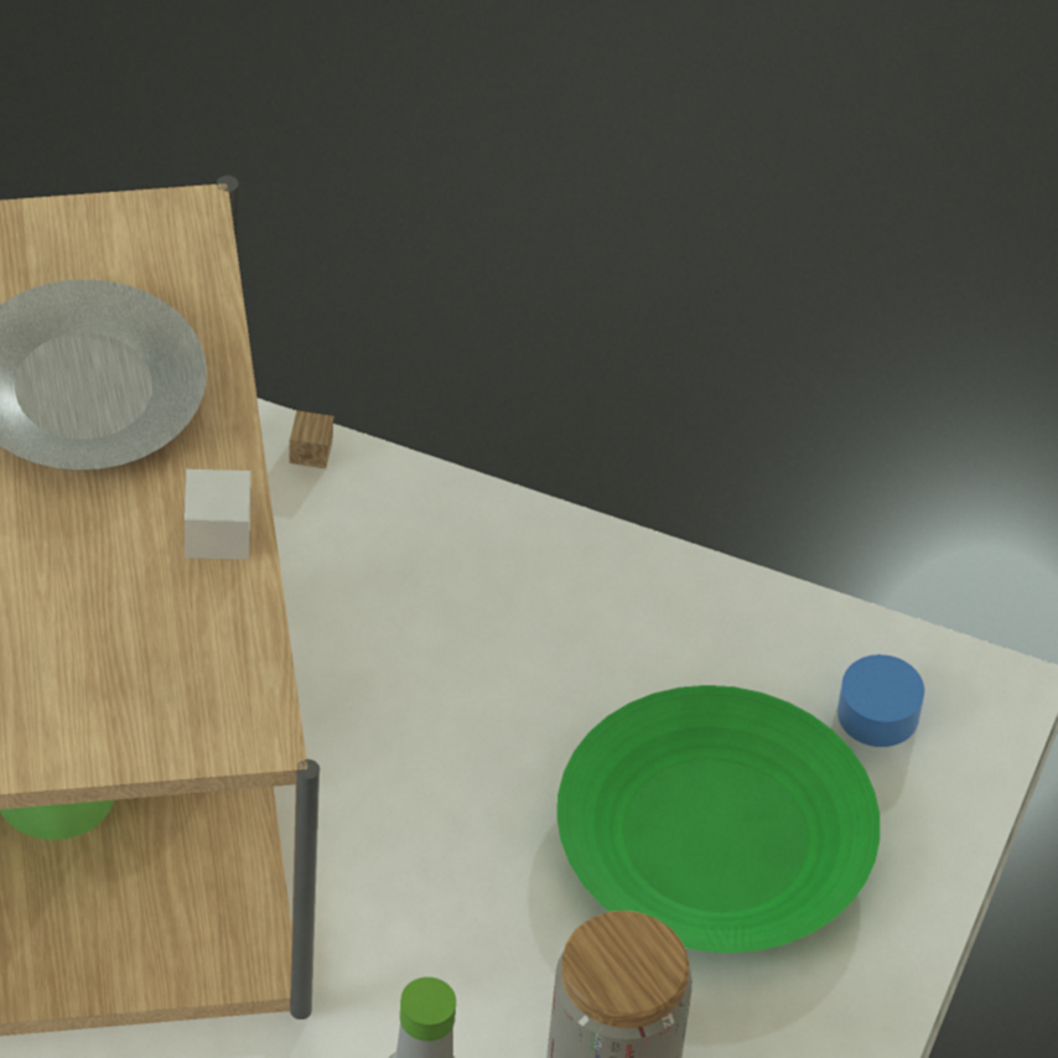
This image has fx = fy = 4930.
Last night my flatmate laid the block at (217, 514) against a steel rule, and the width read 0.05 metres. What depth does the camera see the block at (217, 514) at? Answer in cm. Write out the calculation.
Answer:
Actual size = 5.0 cm (from the question)
Opposite edges: (185, 513), (249, 515)
Size in the image = √((249 − 185)² + (515 − 513)²) = 64 px
Depth = focal length × actual size / size in the image = 4930 × 5.0 / 64 = 385.2 cm
